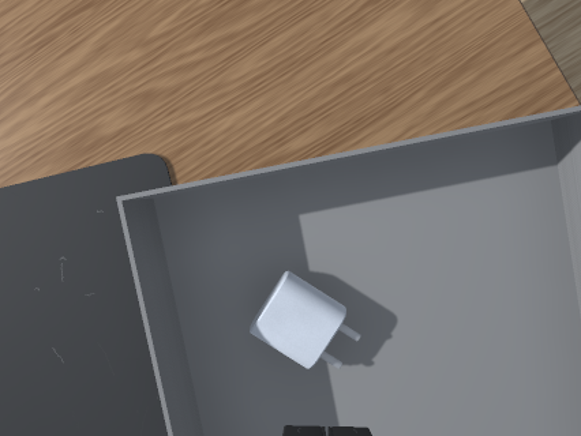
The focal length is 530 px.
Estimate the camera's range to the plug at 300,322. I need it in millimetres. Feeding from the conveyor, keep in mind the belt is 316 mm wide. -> 284 mm.
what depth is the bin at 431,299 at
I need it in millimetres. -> 309 mm.
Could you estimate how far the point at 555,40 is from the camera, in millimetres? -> 914 mm.
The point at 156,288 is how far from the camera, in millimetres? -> 273 mm.
